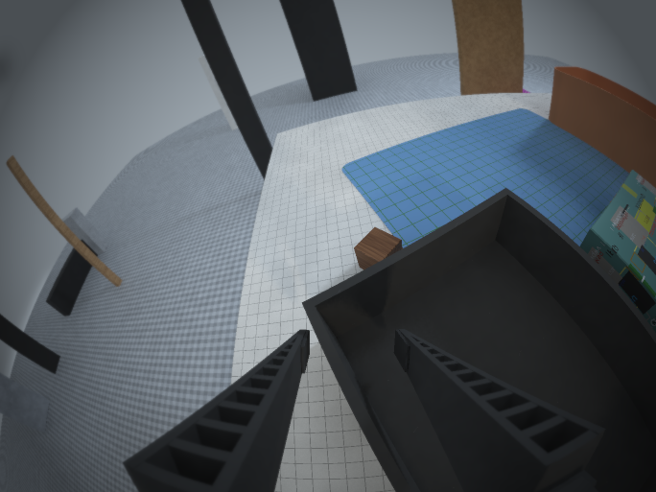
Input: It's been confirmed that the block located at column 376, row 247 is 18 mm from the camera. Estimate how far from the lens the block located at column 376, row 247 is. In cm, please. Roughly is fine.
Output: It looks closer to 18 centimetres, so I'd double-check that 18 mm.
